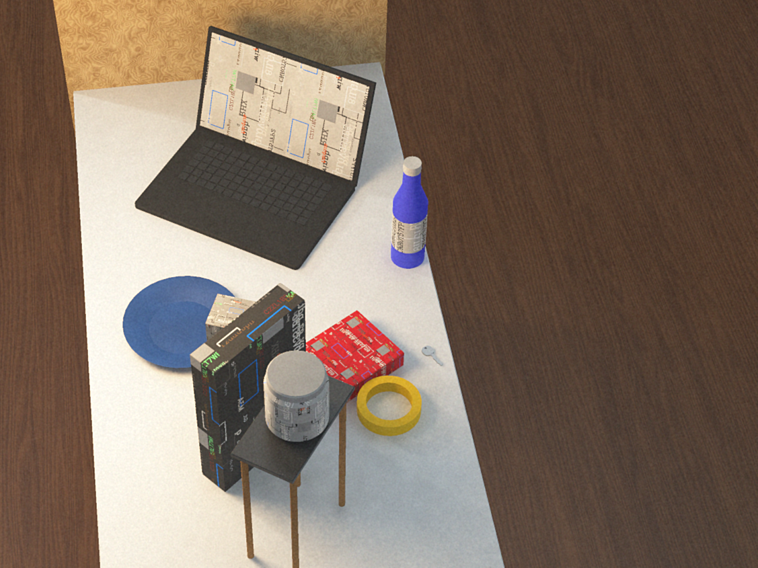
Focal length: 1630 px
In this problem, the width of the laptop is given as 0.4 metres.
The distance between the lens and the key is 3.2 metres.
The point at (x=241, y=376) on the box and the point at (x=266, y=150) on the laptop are 0.9 metres apart.
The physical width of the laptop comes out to 0.4 metres.
